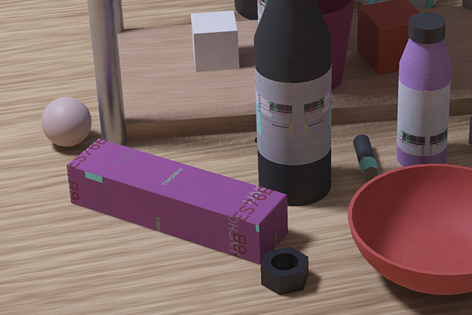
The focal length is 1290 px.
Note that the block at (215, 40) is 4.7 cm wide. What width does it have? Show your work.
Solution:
Real span = 4.7 cm (given)
No estimate is needed, so the answer is 4.7 cm.
